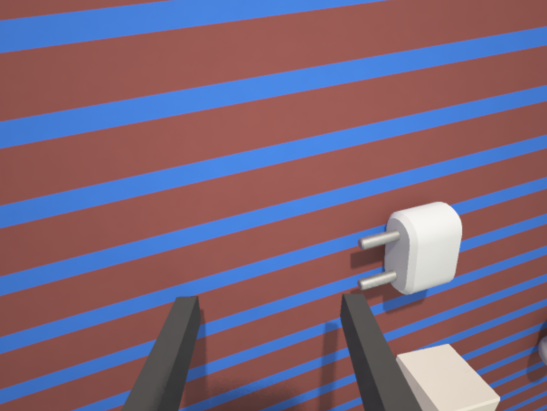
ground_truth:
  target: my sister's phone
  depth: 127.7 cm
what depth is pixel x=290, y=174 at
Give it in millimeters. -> Around 105 mm.
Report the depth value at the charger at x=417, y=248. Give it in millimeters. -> Around 110 mm.
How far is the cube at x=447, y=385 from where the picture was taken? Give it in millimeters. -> Around 147 mm.
